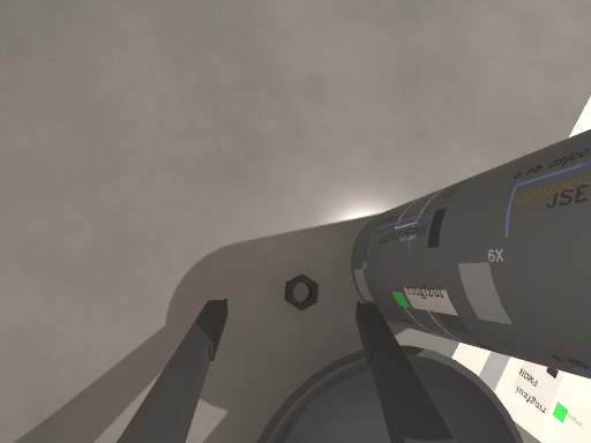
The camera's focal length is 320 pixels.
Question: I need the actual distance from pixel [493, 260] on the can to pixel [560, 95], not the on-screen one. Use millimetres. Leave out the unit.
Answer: 191

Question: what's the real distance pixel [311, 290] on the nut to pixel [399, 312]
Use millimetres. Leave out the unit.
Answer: 38

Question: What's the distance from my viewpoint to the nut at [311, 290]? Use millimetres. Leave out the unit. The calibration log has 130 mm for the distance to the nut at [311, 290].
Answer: 130

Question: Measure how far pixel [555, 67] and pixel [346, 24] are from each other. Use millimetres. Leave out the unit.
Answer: 126

